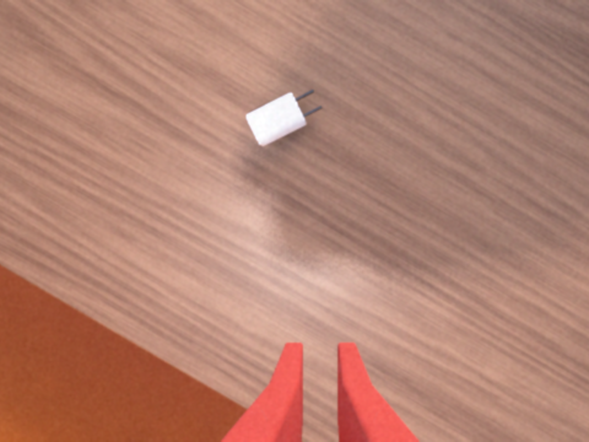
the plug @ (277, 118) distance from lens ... 37.3 centimeters.
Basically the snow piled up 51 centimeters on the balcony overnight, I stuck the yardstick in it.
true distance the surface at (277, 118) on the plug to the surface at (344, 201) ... 7.8 centimeters.
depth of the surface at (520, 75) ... 37.7 centimeters.
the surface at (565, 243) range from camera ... 38.5 centimeters.
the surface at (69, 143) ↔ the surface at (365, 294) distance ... 25 centimeters.
